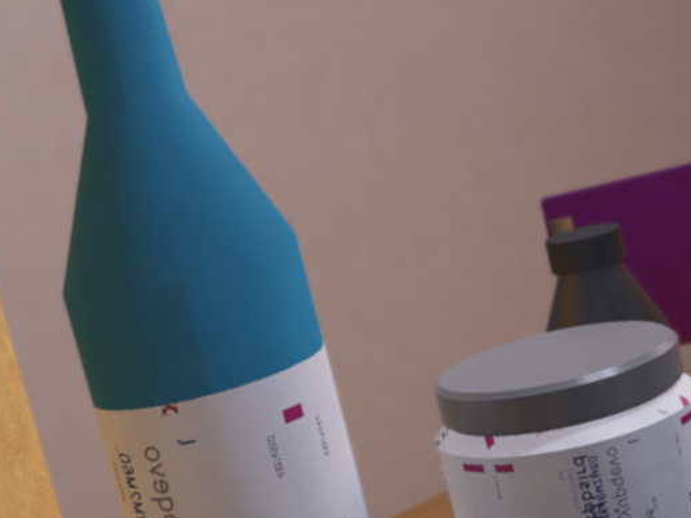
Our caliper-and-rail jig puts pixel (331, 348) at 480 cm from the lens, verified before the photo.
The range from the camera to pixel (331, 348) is 480 cm.
